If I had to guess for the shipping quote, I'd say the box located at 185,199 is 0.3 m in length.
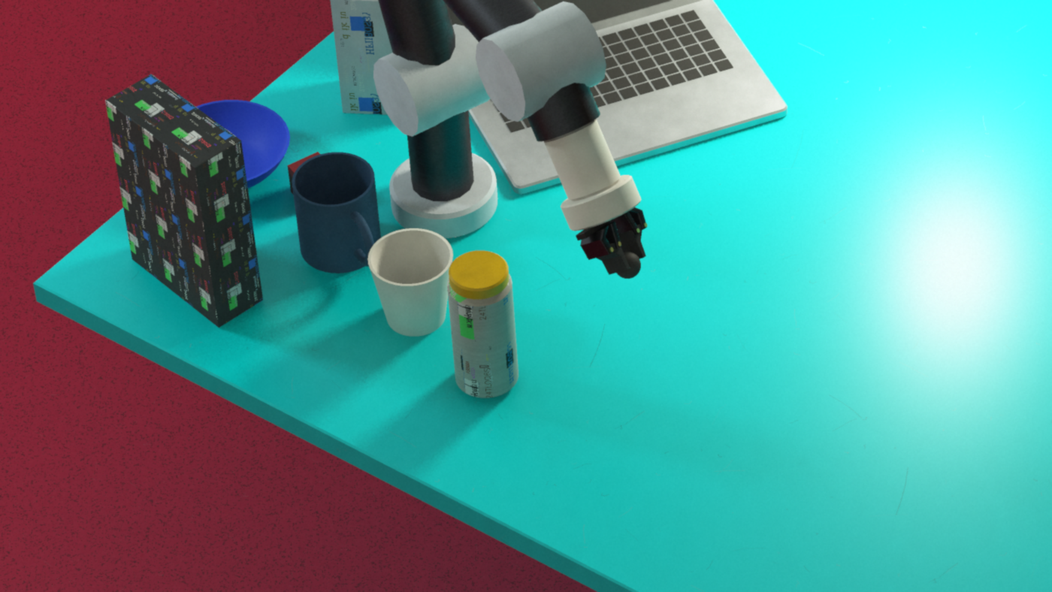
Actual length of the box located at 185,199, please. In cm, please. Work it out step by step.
Depth ~ 371.8 cm
Edges: (167, 86), (206, 317)
Size in the image = sqrt((206 - 167)**2 + (317 - 86)**2) = 234 px
Focal length ~ 3630 px
True size = depth * size in the image / focal length = 371.8 * 234 / 3630 = 24.0 cm
